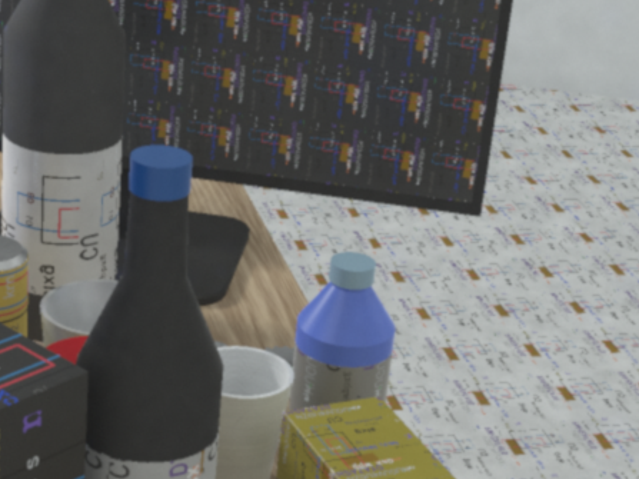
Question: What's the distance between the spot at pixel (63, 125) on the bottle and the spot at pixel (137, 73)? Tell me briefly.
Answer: Approximately 0.173 metres.

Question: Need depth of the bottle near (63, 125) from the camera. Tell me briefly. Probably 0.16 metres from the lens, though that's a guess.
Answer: Depth: 1.145 metres.

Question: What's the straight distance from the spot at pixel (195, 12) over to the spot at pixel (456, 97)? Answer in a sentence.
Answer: They're about 0.22 metres apart.

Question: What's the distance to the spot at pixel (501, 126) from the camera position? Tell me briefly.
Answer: Approximately 4.228 metres.

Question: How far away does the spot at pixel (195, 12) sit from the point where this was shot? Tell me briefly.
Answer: Roughly 1.279 metres from the viewpoint.

